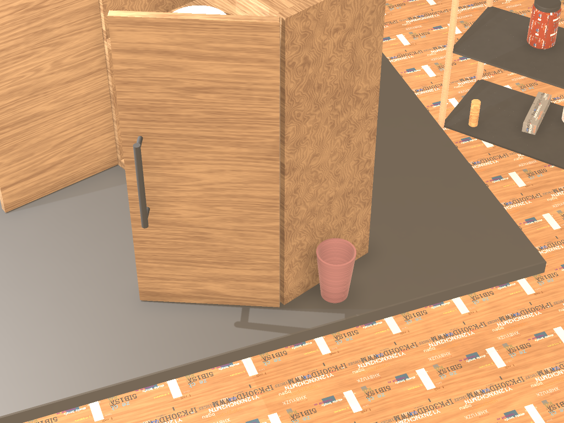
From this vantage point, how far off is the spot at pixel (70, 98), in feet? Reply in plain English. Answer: 7 ft, roughly.
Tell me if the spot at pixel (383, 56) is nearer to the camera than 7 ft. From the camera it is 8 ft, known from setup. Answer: Nope.
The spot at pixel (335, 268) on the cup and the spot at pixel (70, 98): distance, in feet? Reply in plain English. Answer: I get 2 ft.
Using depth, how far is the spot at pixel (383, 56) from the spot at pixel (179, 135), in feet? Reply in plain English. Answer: 3 ft
